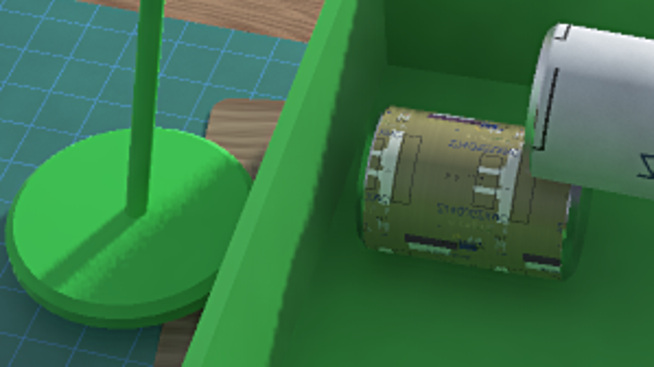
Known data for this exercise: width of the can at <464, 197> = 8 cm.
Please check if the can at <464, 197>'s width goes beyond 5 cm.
yes

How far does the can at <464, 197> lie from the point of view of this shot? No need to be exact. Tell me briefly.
It's 109 cm away.

